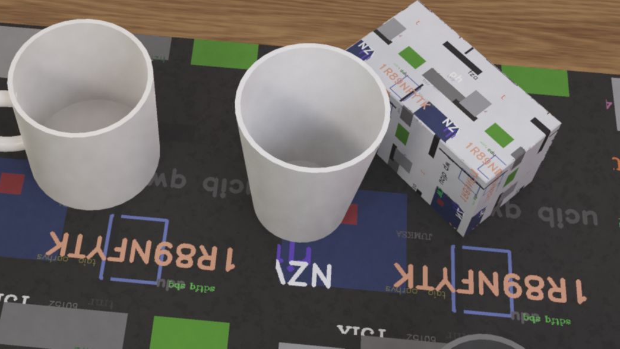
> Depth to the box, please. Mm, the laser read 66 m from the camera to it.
About 66 cm, going by the photo. Is 66 m a typo?
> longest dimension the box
Approx. 14 cm
